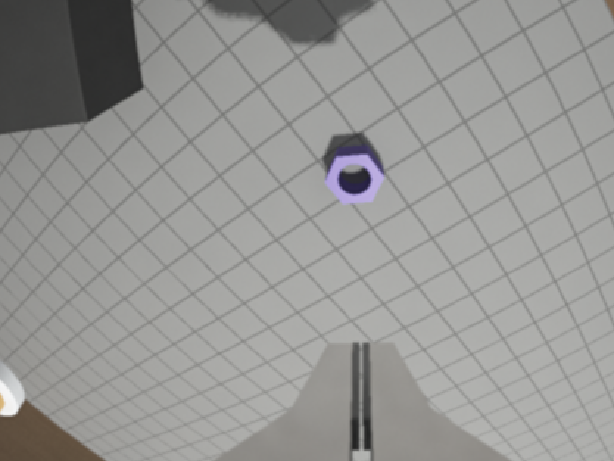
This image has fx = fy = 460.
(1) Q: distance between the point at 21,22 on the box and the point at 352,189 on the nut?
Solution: Roughly 17.9 centimeters
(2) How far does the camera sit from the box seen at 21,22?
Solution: Roughly 15.8 centimeters
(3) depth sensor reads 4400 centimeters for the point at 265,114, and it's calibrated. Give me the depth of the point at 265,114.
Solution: 4400 centimeters can't be right. It looks like about 22.8 centimeters.
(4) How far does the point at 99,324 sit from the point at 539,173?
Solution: Roughly 31.8 centimeters
